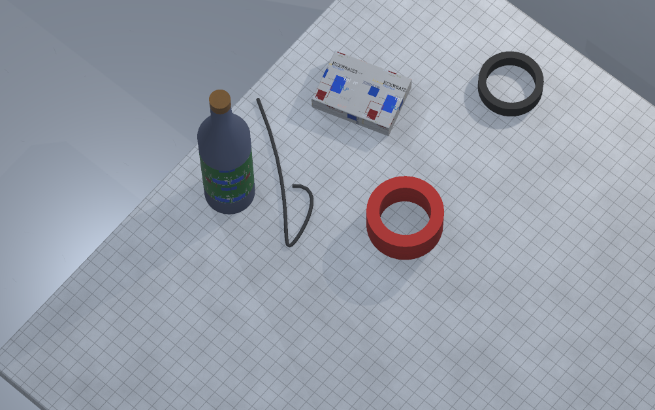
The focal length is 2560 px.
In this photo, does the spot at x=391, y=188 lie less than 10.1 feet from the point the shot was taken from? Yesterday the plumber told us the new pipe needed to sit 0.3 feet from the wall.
No.
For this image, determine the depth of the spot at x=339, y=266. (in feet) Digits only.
12.4
